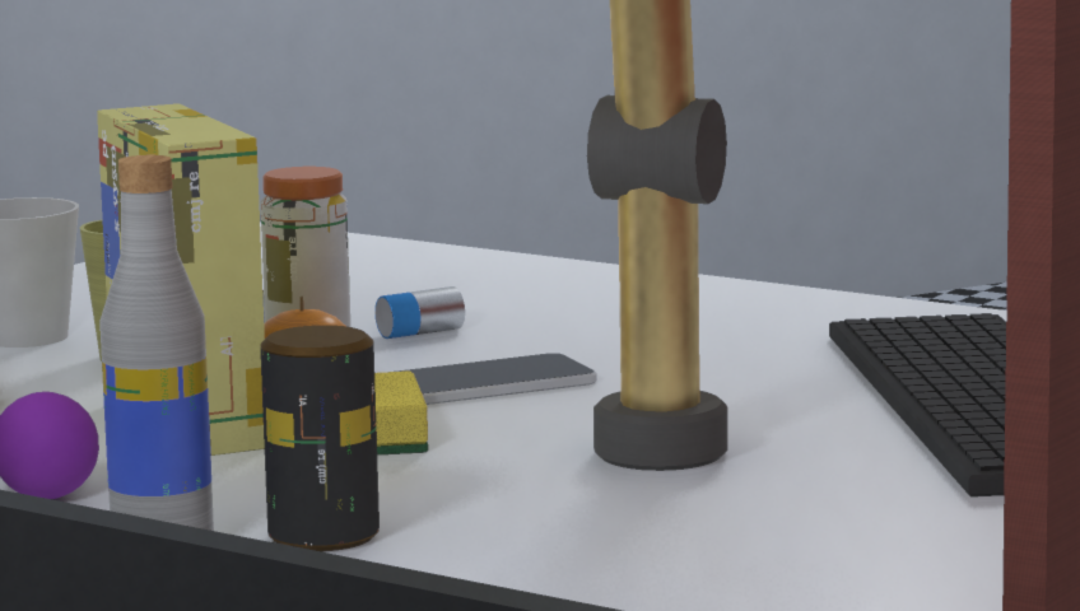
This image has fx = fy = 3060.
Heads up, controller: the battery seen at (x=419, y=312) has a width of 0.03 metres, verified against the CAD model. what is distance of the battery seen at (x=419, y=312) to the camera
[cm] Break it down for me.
Physical size = 3.0 cm, as given
Endpoints: (417, 292), (422, 332)
Size in the image = √((422 − 417)² + (332 − 292)²) = 40 px
Distance from the camera = focal length × physical size / size in the image = 3060 × 3.0 / 40 = 229.5 cm
